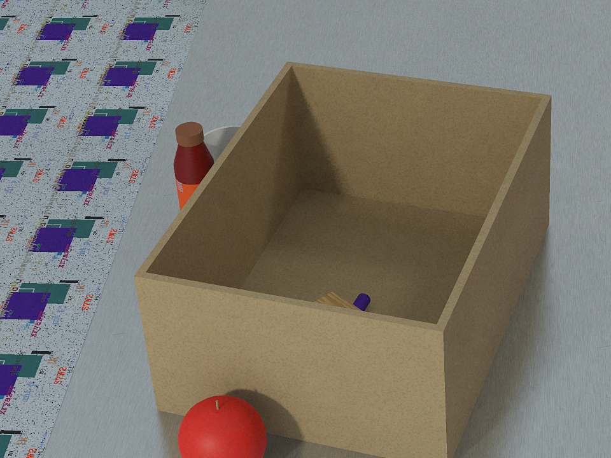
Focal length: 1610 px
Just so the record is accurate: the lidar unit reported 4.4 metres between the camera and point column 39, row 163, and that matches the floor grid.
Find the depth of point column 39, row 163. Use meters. 4.4
